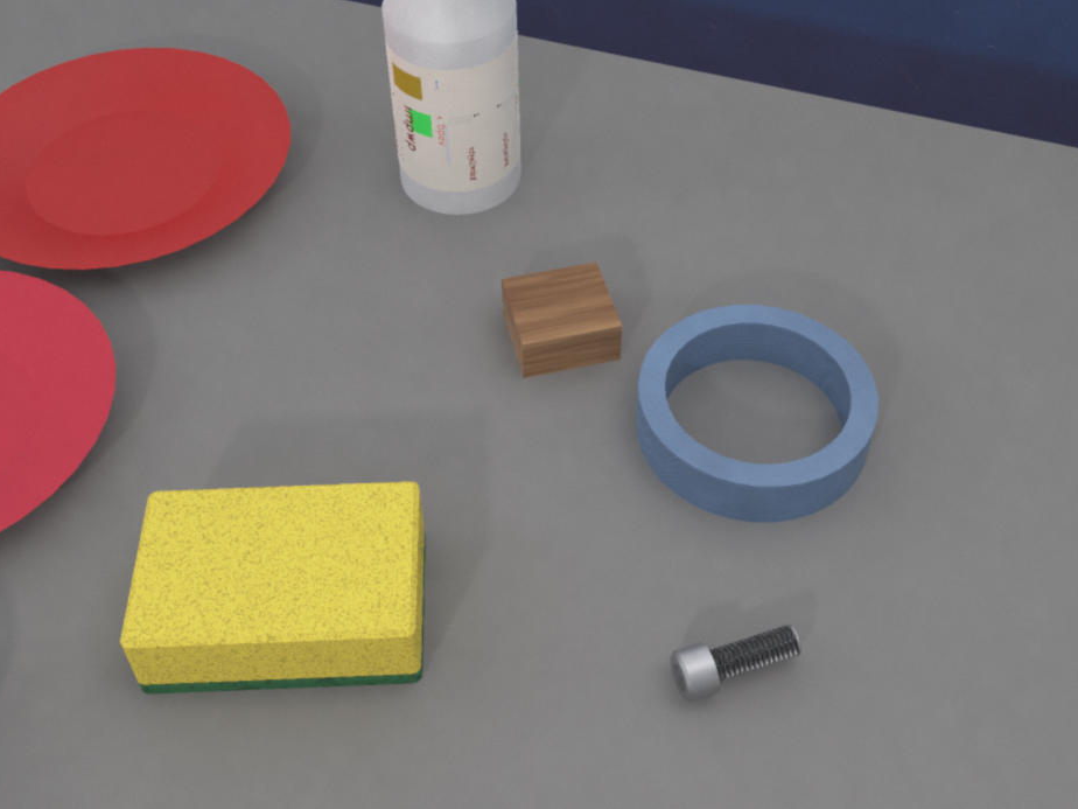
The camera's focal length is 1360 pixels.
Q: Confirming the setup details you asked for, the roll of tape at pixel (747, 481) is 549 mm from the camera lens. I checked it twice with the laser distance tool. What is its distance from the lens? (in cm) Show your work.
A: Depth = 54.9 cm (given)
There's nothing to calculate: the depth is 54.9 cm.
